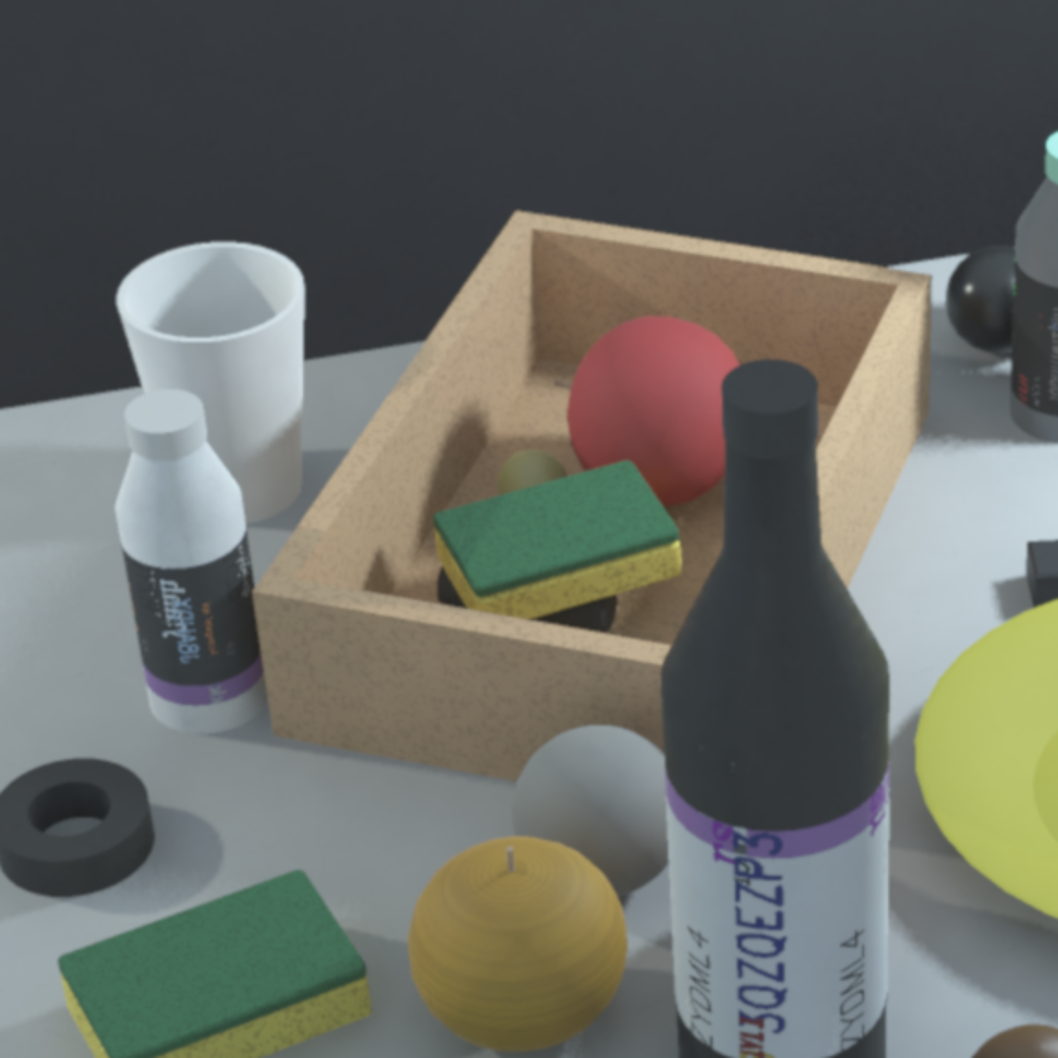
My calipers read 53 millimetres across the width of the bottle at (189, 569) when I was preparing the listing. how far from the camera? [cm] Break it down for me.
Real size = 5.3 cm (given)
Opposite edges: (127, 570), (247, 551)
Apparent size = √((247 - 127)² + (570 - 551)²) = 121 px
Focal length ≈ 3260 px
Distance from the camera = focal length × real size / apparent size = 3260 × 5.3 / 121 = 142.8 cm
